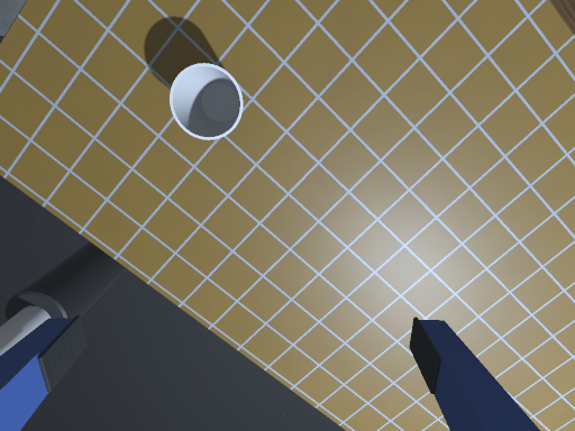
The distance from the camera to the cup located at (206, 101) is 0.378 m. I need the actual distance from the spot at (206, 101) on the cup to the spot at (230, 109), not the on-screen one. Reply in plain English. 0.028 m
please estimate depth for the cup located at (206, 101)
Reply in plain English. No need to estimate: it's 0.378 m.
